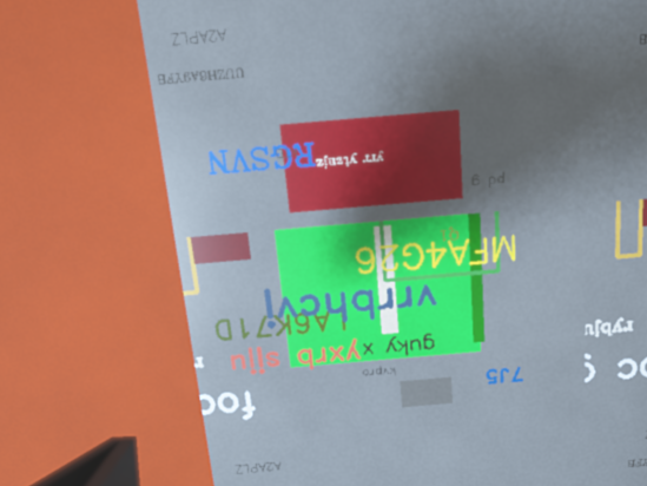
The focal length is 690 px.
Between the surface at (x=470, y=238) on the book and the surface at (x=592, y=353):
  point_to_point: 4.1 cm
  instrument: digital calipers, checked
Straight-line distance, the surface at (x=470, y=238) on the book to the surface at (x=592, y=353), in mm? 41
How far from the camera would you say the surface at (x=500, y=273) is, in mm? 155
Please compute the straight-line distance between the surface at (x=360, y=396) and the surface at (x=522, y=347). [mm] 40
